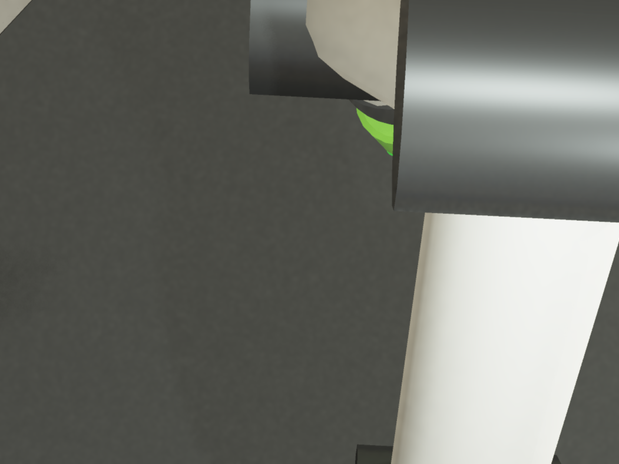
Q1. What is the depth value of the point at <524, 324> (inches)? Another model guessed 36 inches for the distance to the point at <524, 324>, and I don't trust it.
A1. 28.8 inches

